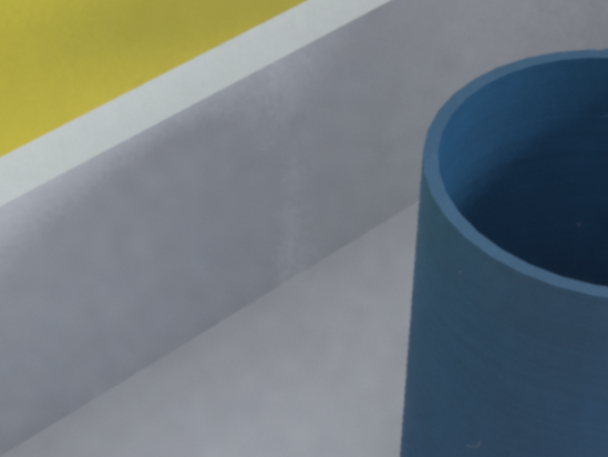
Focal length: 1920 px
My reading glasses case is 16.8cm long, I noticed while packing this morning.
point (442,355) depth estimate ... 39cm.
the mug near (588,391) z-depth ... 36.8cm.
